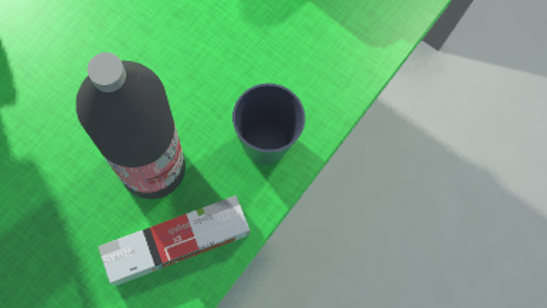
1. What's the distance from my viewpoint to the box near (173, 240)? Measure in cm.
78.4 cm
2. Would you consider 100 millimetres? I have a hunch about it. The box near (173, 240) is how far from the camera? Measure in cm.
78.4 cm
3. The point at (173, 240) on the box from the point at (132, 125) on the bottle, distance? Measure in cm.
22.7 cm
